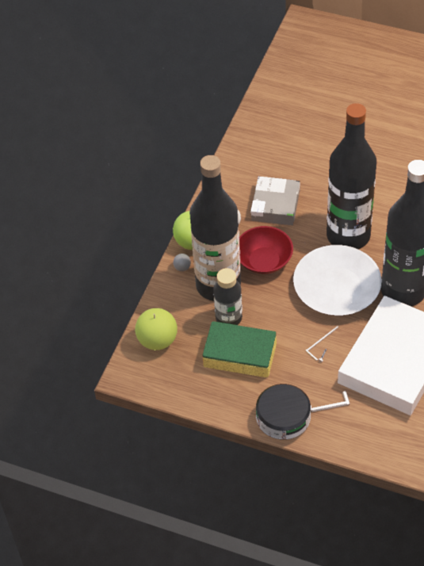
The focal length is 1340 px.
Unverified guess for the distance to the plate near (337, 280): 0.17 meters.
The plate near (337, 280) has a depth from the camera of 2.24 meters.
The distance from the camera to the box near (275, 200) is 2.32 meters.
